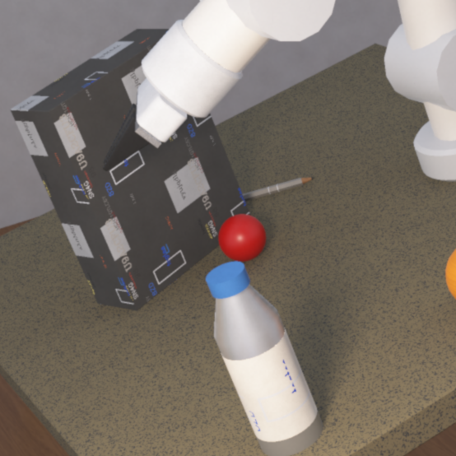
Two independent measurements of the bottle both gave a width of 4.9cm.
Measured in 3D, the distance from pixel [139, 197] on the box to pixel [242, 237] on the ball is 10.3cm.
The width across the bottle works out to 4.9cm.
